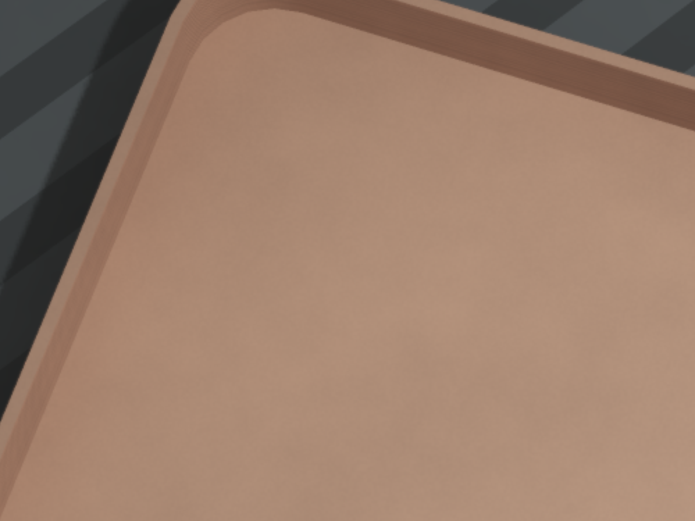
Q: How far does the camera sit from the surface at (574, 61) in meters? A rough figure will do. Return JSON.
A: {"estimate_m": 0.82}
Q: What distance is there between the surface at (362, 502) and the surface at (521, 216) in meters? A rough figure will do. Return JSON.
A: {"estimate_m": 0.08}
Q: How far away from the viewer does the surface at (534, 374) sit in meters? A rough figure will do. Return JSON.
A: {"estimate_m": 0.81}
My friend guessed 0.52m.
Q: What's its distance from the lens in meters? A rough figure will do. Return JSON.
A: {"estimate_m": 0.81}
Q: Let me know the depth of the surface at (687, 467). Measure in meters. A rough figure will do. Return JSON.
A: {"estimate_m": 0.8}
